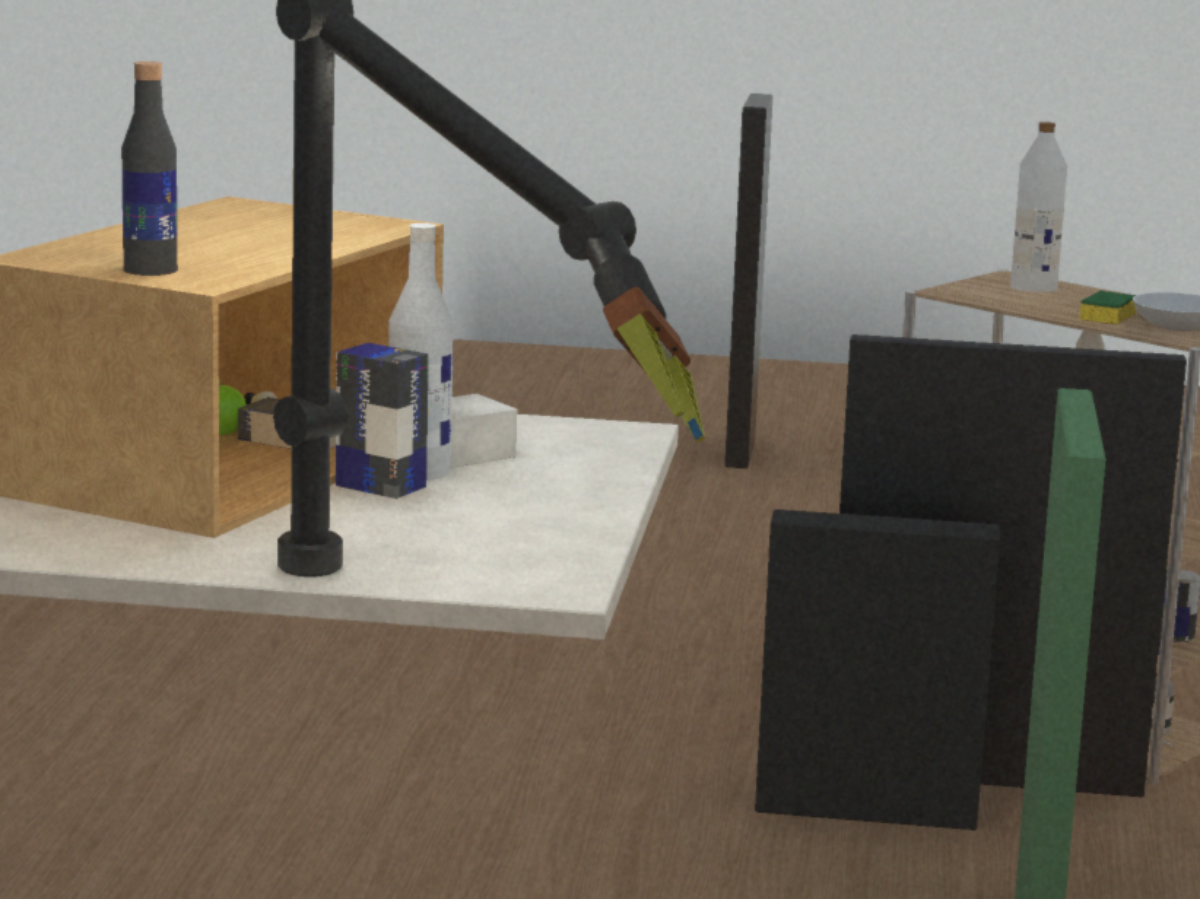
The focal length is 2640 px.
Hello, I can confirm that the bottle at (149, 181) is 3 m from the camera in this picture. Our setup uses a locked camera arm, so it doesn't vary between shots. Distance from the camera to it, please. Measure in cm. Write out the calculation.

Distance ≈ 300.0 cm (given)
Answer: 300.0 cm
